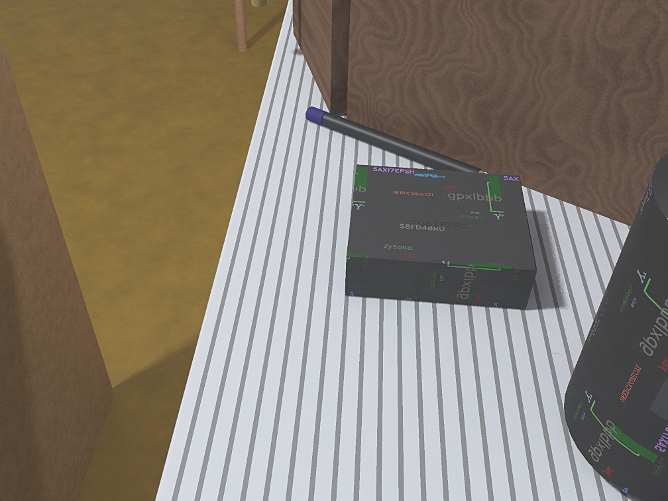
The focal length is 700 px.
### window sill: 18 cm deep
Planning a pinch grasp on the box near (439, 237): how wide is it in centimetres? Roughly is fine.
Approx. 9 cm

